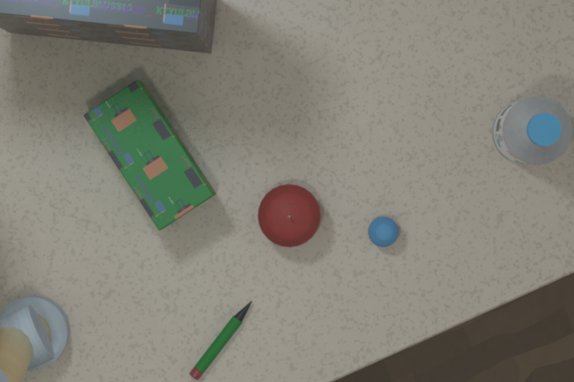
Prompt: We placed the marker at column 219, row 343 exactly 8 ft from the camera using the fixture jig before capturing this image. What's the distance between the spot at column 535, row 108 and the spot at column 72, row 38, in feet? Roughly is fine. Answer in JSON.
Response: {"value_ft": 2}

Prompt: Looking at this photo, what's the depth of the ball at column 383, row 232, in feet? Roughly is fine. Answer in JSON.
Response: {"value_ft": 8}

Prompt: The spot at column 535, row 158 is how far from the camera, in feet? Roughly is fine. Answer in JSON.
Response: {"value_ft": 8}

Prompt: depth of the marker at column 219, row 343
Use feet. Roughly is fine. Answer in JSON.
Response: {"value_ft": 8}

